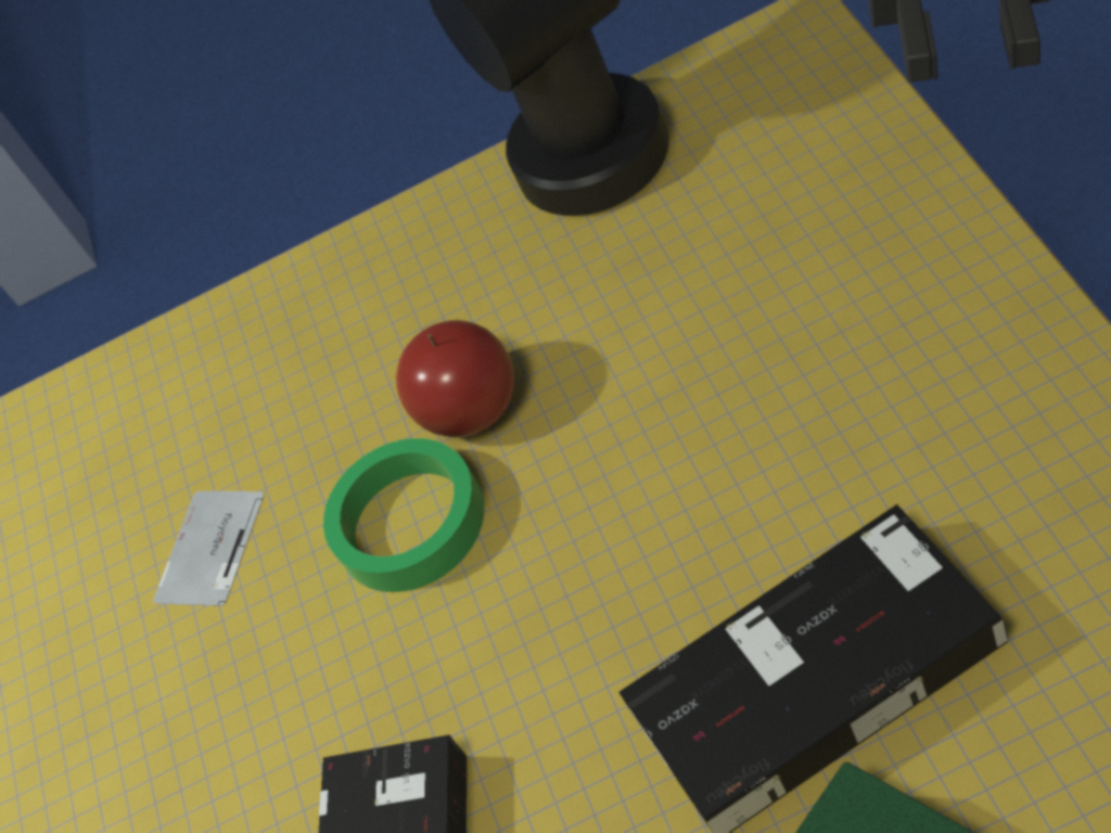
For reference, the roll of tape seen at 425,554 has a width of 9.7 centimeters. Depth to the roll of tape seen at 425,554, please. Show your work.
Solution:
Actual size = 9.7 cm (your figure)
Opposite edges: (341, 562), (468, 467)
Size in pixels = √((468 - 341)² + (562 - 467)²) = 159 px
Focal length ≈ 1720 px
Depth = focal length · actual size / size in pixels = 1720 · 9.7 / 159 = 104.9 cm
